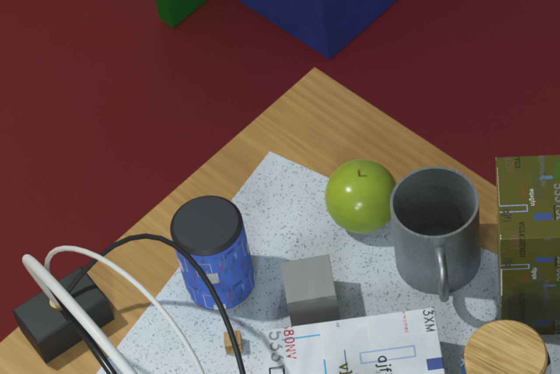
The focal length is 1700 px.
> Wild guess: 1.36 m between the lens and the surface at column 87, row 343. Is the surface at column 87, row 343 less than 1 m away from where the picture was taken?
no
